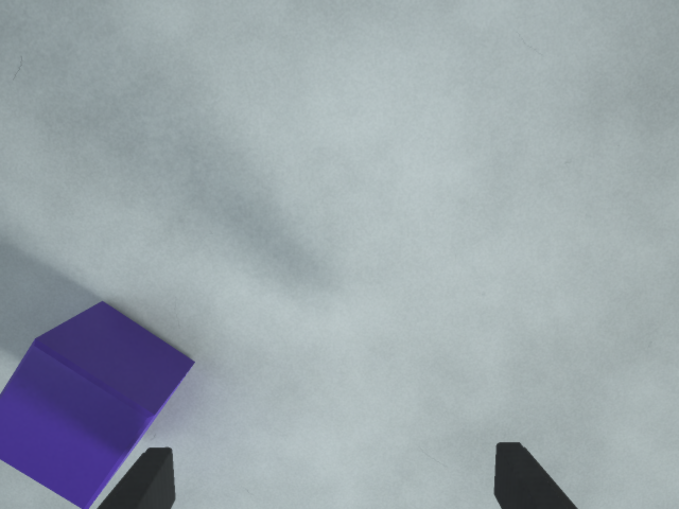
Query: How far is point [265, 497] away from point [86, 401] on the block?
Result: Around 73 mm.
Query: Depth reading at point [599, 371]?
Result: Around 148 mm.
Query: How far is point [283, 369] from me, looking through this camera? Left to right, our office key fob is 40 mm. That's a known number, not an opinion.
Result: Around 150 mm.
